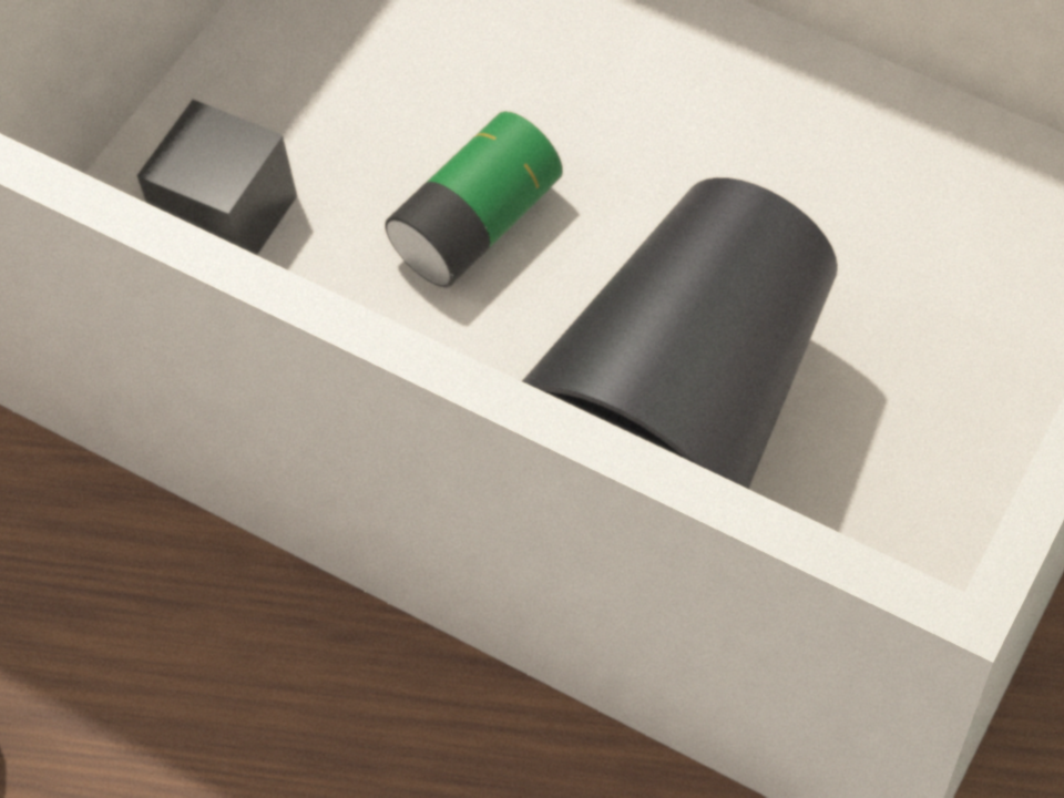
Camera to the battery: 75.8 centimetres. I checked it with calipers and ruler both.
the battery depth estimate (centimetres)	75.8
